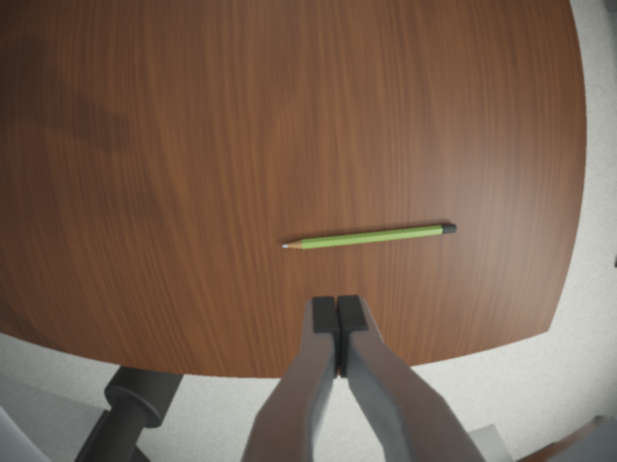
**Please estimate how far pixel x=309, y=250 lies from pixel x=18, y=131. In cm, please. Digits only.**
33.9

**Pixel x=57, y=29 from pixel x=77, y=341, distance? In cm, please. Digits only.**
36

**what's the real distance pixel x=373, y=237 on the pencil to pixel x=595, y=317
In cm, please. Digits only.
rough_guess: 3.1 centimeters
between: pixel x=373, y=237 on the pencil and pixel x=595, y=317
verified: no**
193.6

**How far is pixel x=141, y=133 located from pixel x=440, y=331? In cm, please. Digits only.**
31.8

